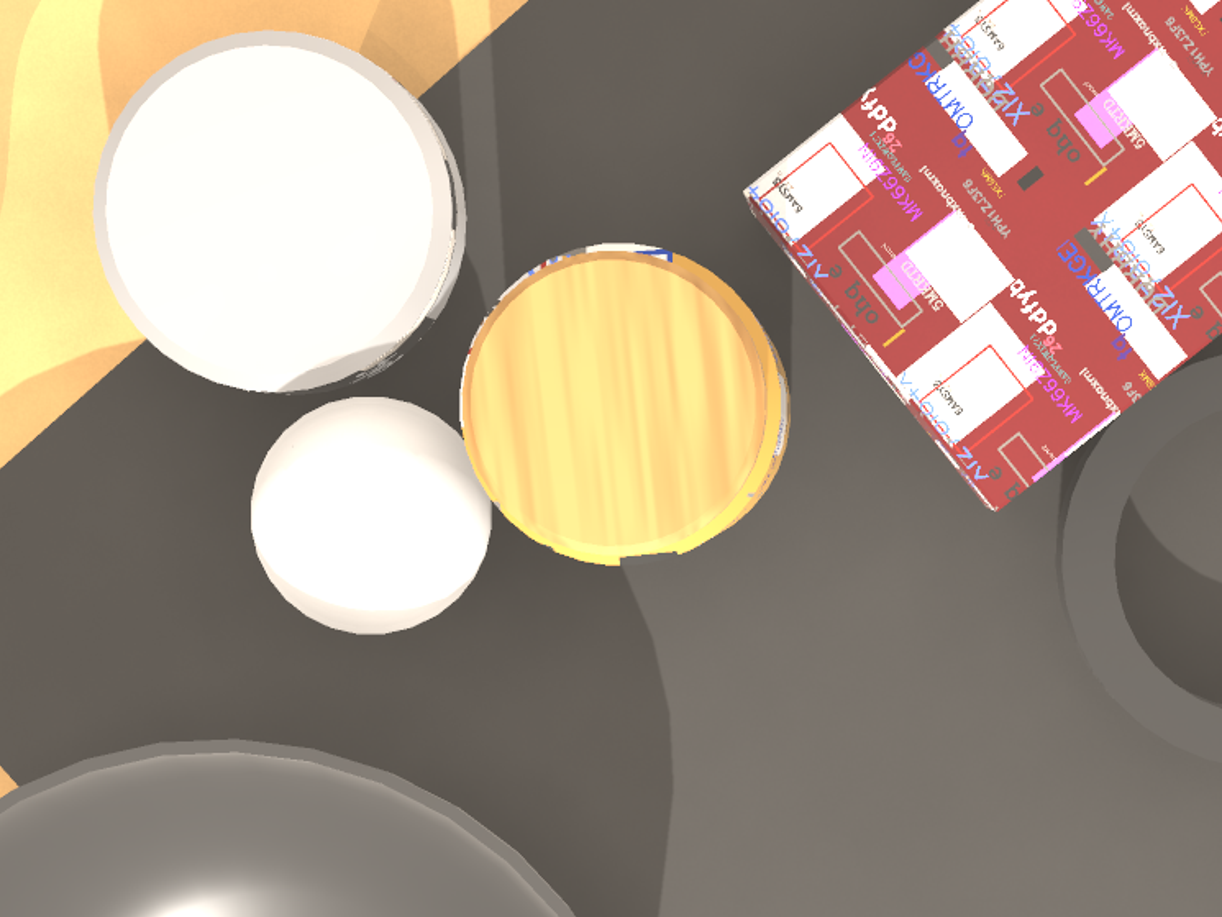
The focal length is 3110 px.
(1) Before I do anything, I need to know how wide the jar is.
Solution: Around 6.9 cm, I'd say.
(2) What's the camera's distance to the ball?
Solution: Roughly 71.5 cm.
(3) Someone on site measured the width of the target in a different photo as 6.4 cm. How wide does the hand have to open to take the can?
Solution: Roughly 8.7 cm.
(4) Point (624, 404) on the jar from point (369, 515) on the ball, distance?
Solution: Straight line: 9.6 cm.
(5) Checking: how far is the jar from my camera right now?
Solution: Approximately 64.7 cm.
